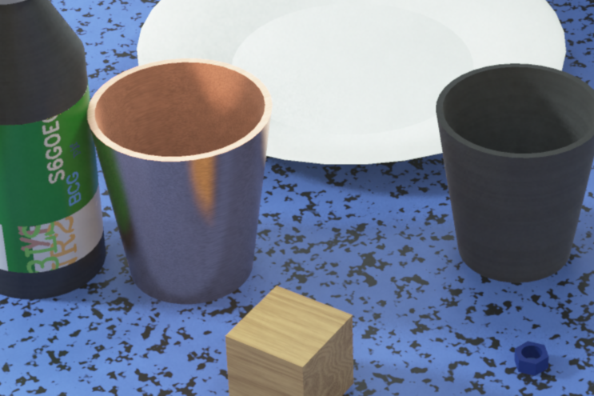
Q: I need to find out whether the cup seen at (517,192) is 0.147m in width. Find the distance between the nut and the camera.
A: Approximately 0.836m
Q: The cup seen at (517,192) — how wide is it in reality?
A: Approximately 0.063m
